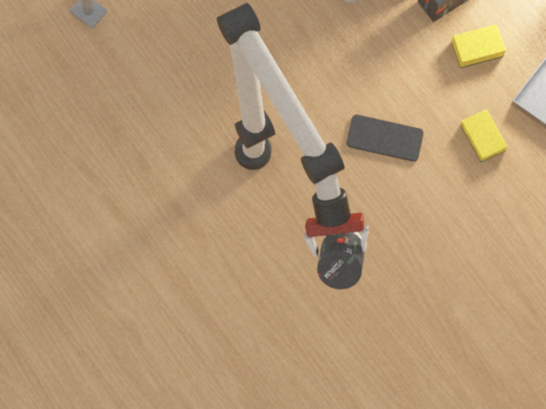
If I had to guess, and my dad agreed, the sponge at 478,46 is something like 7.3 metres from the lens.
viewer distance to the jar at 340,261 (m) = 4.17
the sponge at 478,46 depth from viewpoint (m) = 4.64
